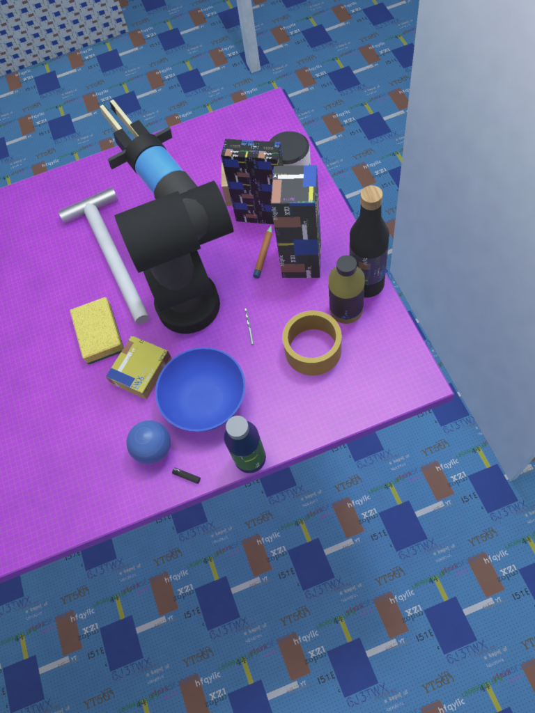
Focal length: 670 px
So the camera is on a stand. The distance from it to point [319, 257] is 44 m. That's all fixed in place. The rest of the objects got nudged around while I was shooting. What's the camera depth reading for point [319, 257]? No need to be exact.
That 44 m doesn't fit this picture. I'd estimate 44 inches.

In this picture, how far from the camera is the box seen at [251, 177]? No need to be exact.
44 inches.

